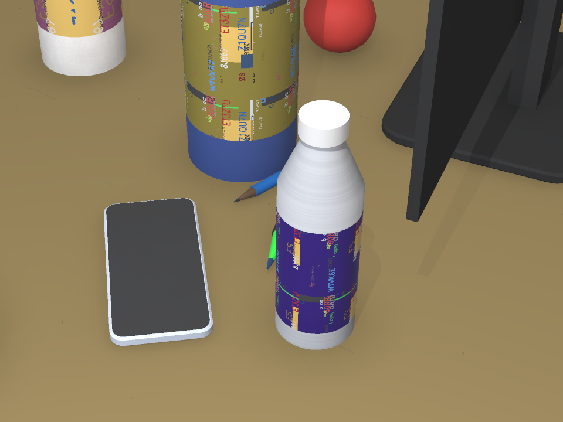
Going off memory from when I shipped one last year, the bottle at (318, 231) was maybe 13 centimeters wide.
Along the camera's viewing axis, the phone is 78.2 centimeters out.
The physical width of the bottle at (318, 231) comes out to 5.3 centimeters.
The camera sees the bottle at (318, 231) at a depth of 67.3 centimeters.
